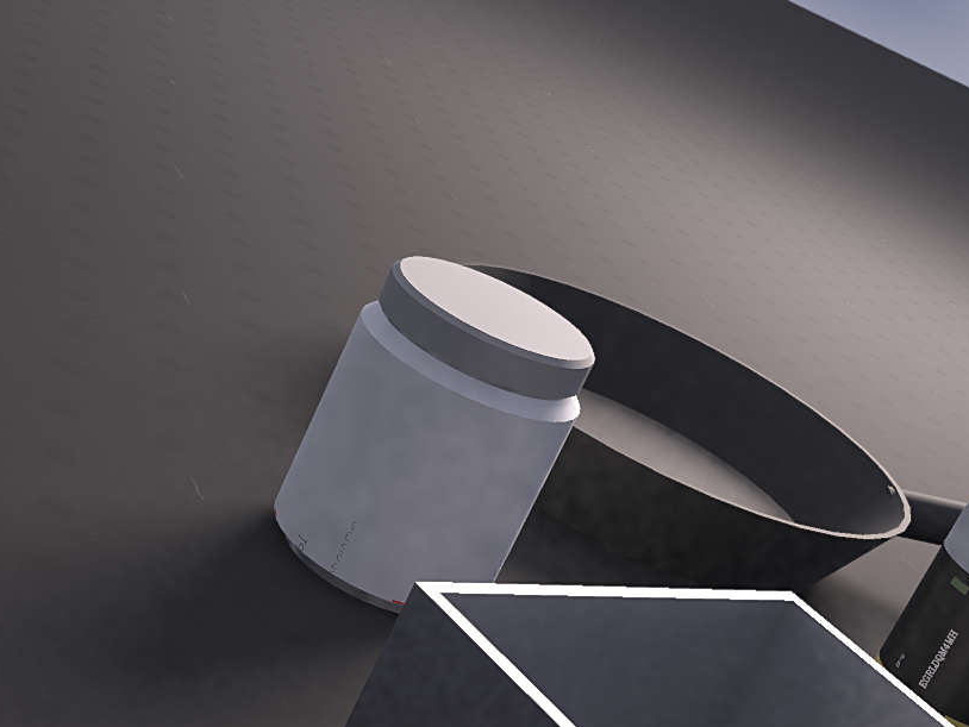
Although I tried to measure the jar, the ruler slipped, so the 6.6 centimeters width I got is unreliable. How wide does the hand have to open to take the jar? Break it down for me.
Distance: about 61.7 cm
Opposite edges: (326, 388), (537, 493)
Apparent size = sqrt((537 - 326)^2 + (493 - 388)^2) = 236 px
Focal length: about 1890 px
True size = distance * apparent size / focal length = 61.7 * 236 / 1890 = 7.7 cm
